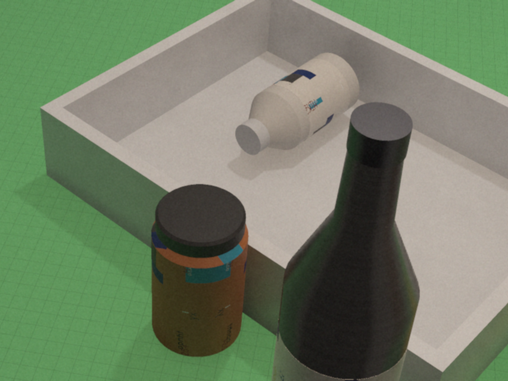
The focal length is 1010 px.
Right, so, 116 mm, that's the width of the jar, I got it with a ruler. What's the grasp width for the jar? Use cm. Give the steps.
Real size ≈ 11.6 cm (given)
So the width is 11.6 cm.
